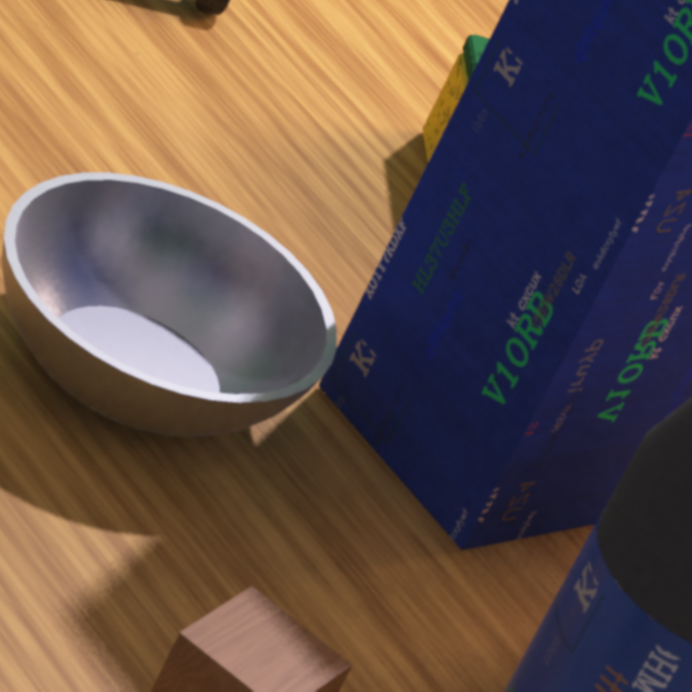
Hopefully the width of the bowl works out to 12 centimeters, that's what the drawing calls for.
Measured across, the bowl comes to 9 centimeters.
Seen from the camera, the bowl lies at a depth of 127 centimeters.
